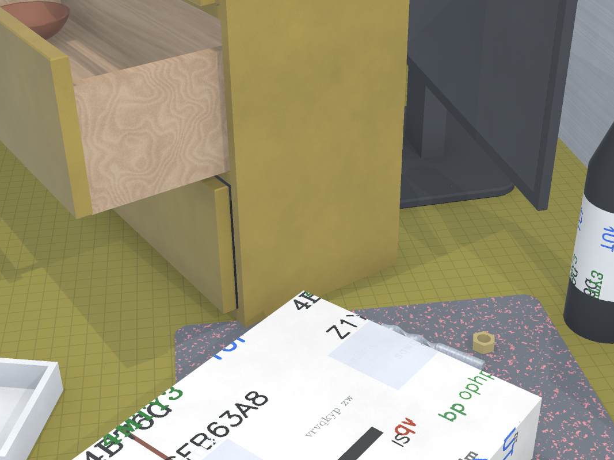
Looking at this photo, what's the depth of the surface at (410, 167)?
949 mm
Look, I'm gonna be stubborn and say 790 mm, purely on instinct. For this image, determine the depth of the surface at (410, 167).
949 mm
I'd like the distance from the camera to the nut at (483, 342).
698 mm
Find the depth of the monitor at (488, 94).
745 mm
